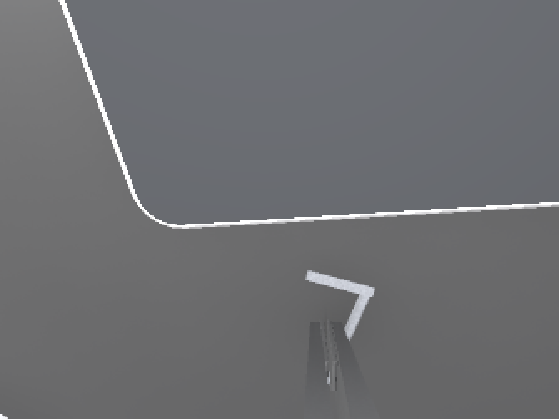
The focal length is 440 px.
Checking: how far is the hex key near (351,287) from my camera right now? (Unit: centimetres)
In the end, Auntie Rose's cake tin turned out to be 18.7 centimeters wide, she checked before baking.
~11.7 centimeters.
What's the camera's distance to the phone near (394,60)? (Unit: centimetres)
~8.2 centimeters.
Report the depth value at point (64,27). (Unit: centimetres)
~9.6 centimeters.
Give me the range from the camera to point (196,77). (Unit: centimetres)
~8.9 centimeters.
